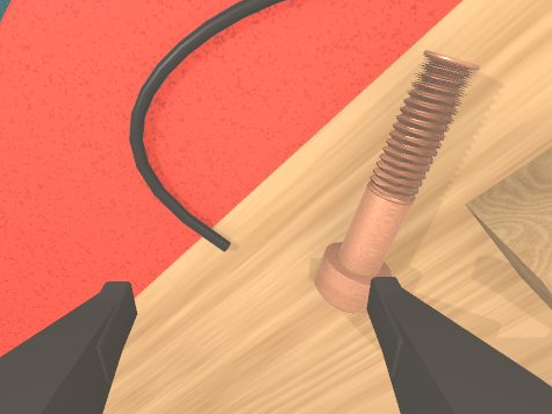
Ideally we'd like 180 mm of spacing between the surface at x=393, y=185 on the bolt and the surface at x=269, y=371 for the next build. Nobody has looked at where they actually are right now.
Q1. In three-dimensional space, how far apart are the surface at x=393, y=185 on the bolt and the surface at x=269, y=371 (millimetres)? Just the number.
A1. 142

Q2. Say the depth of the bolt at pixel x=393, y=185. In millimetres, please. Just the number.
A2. 144

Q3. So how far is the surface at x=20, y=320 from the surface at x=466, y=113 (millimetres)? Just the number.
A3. 249

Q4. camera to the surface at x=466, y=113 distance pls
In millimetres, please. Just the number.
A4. 154

